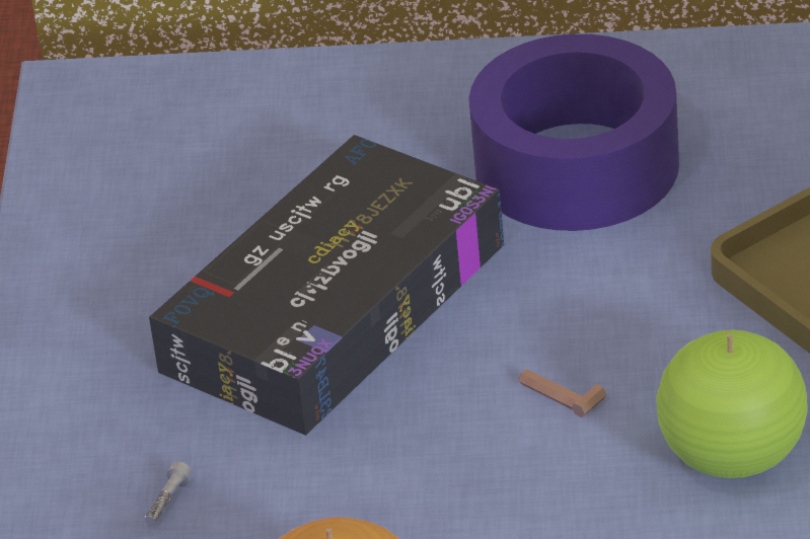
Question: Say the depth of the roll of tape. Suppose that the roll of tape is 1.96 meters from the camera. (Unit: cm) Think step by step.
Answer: Distance from the camera = 196.0 cm (from the question)
No estimate is needed, so the answer is 196.0 cm.
